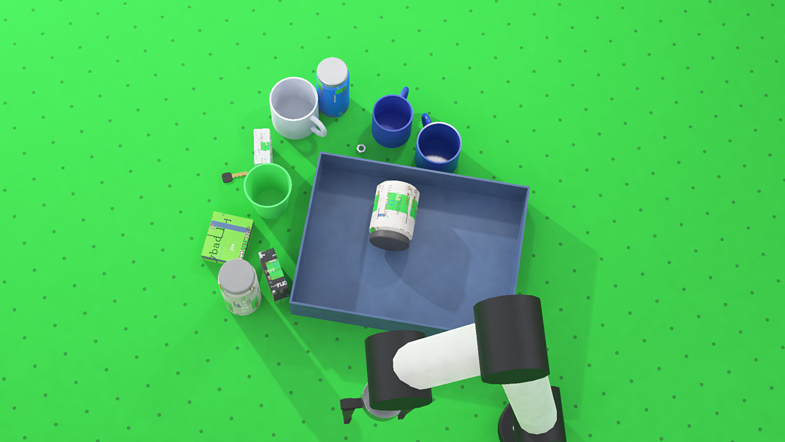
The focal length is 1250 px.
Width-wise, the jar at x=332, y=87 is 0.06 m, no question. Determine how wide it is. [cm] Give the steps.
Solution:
Real size = 6.0 cm (given)
No estimate is needed, so the answer is 6.0 cm.
